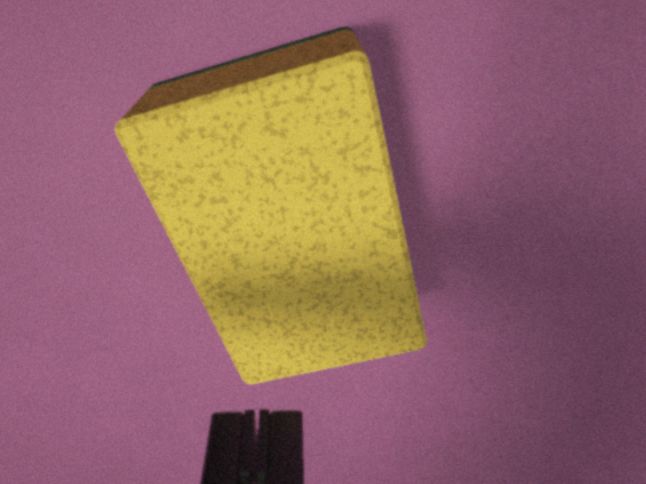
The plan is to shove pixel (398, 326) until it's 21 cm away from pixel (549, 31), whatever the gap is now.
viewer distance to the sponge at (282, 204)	15 cm
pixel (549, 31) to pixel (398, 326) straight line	11 cm
